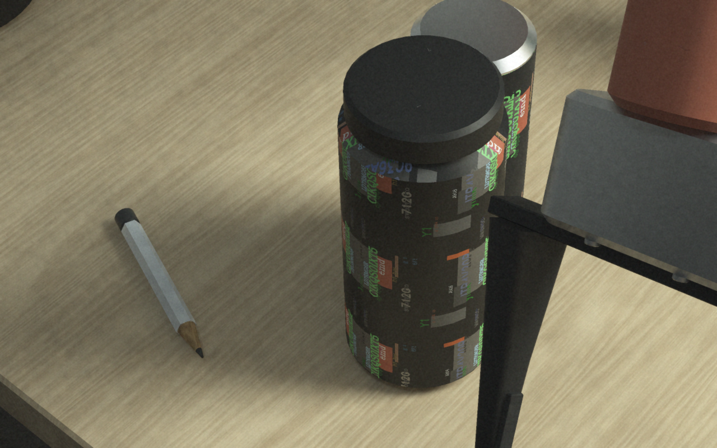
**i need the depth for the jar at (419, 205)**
About 54.9 cm from the camera.

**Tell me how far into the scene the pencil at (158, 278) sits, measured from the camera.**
Close to 67.5 cm.

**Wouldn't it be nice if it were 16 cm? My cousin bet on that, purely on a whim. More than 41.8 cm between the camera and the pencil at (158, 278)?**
Yes.

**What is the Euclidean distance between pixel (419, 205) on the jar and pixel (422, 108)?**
Roughly 3.8 cm.

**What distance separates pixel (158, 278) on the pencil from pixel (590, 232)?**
~29.8 cm

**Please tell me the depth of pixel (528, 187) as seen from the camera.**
Roughly 72.5 cm.

